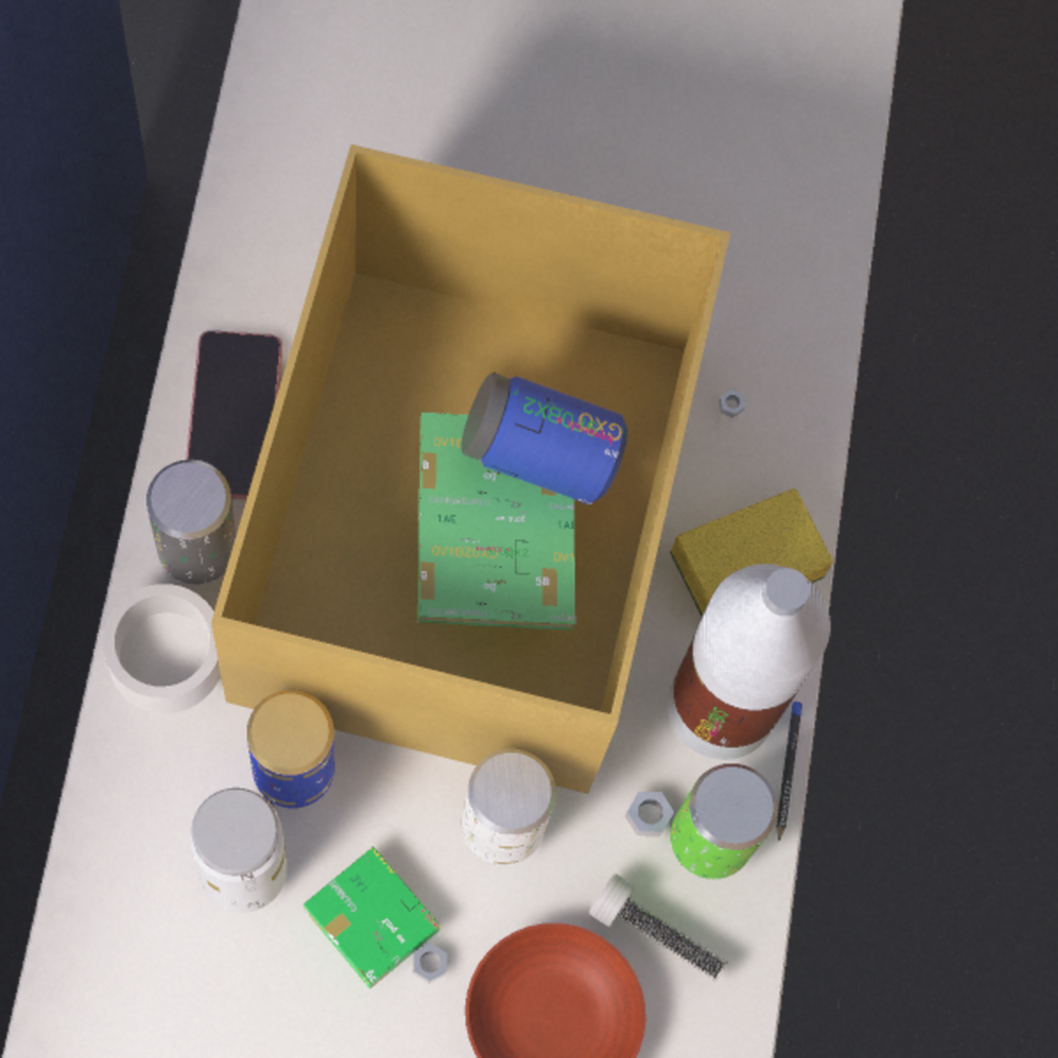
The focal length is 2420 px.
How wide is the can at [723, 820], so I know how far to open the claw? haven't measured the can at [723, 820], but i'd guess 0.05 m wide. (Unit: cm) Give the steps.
Distance from the camera ~ 179.9 cm
Opposite edges: (687, 797), (759, 845)
Span in the image = sqrt((759 - 687)**2 + (845 - 797)**2) = 87 px
True span = distance from the camera * span in the image / focal length = 179.9 * 87 / 2420 = 6.5 cm
